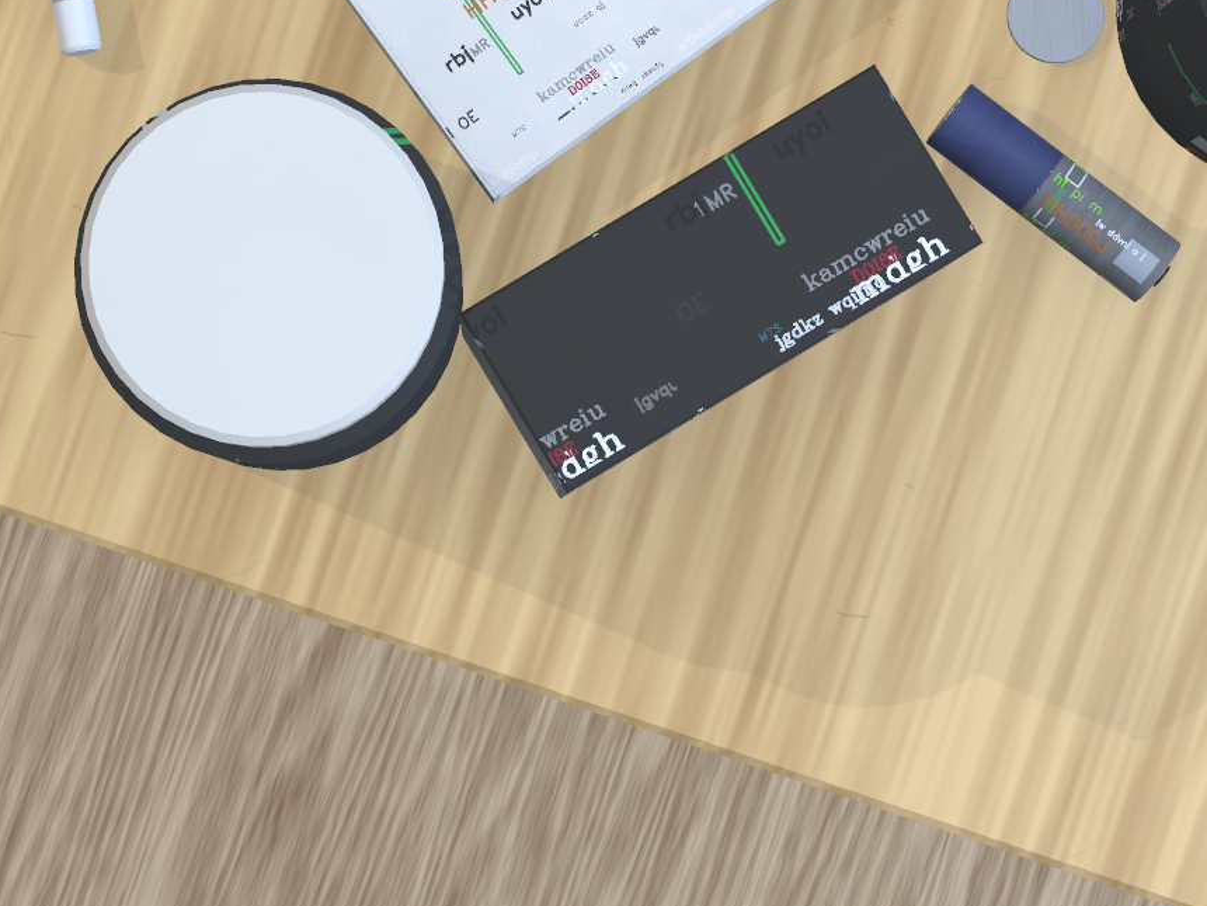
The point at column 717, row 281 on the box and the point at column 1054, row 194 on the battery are 117 millimetres apart.
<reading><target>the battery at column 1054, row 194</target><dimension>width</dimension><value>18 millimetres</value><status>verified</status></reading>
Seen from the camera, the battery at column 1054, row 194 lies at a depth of 898 millimetres.
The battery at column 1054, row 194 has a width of 18 millimetres.
